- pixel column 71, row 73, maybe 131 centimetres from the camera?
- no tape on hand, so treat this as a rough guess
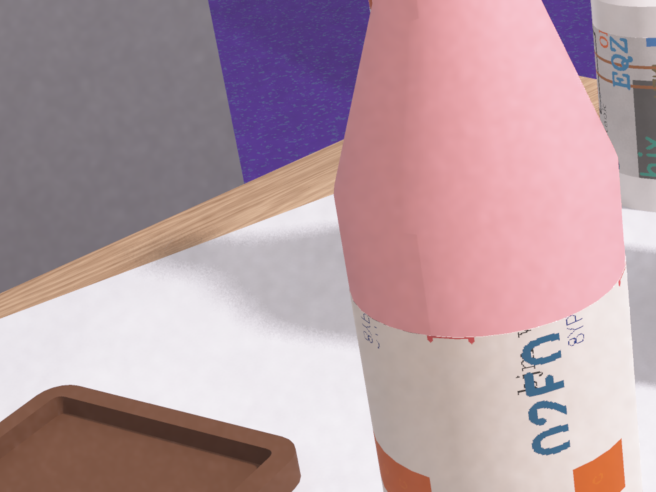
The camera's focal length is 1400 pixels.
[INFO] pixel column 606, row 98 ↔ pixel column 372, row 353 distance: 31 centimetres.
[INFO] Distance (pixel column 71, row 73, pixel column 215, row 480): 58 centimetres.
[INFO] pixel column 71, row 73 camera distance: 98 centimetres.
